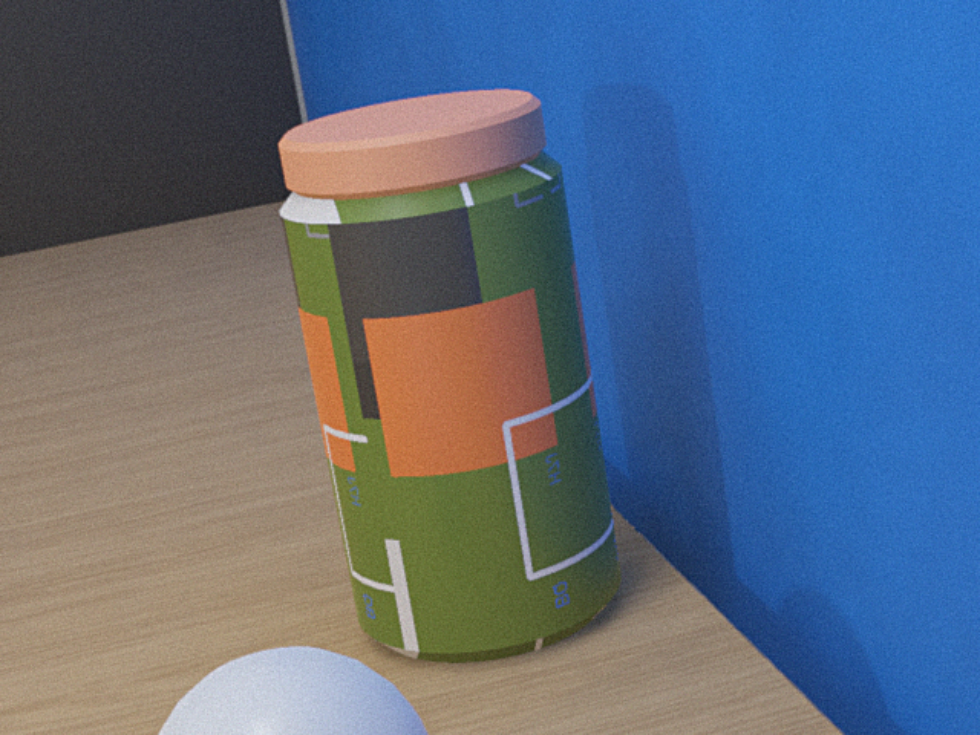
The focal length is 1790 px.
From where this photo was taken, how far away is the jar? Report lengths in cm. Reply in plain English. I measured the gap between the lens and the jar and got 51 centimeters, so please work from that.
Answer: It's 51 centimeters away.
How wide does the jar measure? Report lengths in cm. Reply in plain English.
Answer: 8.3 centimeters
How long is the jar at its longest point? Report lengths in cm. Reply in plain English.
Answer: It's 17.3 centimeters long.
